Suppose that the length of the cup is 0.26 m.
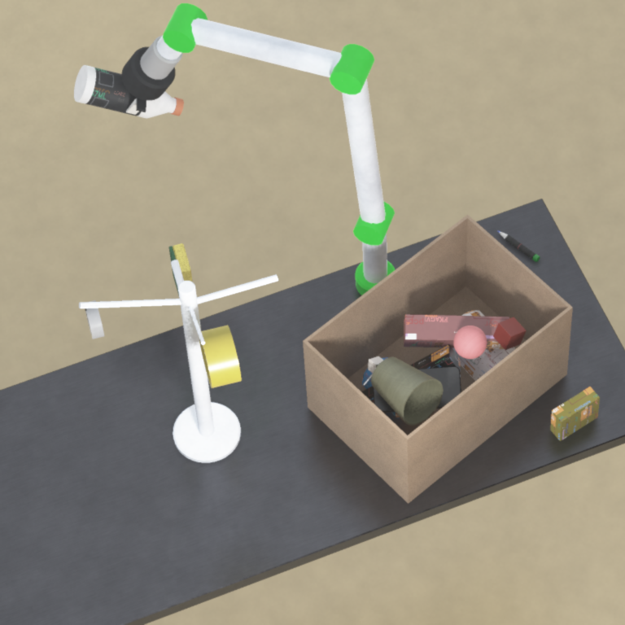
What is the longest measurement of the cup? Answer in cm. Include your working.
Physical span: about 26.0 cm (as stated)
No estimate is needed, so the answer is 26.0 cm.
